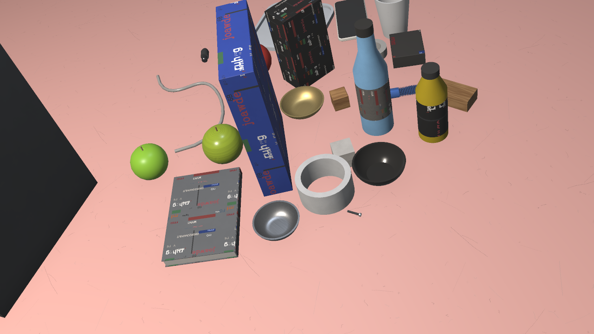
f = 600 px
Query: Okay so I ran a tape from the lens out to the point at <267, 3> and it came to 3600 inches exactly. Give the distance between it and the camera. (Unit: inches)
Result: That 3600 inches doesn't fit this picture. I'd estimate 58.5 inches.
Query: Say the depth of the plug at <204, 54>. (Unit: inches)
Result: About 54 inches.
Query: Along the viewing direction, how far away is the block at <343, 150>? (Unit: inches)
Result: Roughly 41.7 inches from the viewpoint.
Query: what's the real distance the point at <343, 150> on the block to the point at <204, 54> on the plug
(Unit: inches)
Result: 19.1 inches or so.
